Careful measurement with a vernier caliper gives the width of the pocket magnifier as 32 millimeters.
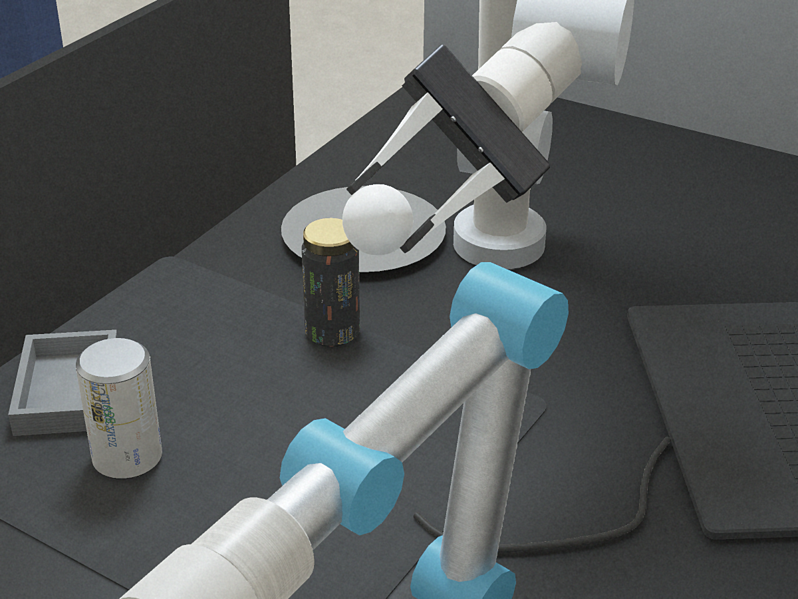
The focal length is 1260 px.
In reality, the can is 65 millimeters wide.
